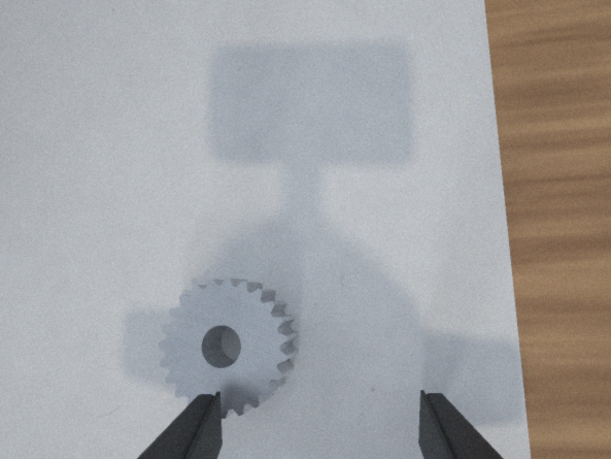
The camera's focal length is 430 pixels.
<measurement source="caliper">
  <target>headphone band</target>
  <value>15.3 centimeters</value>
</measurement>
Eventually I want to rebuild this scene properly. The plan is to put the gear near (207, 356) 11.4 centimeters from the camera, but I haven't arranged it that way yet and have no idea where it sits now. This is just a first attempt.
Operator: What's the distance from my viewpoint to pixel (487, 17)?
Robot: 15 centimeters
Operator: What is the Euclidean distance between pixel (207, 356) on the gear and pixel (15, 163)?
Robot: 12 centimeters
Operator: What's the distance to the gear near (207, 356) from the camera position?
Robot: 14.1 centimeters
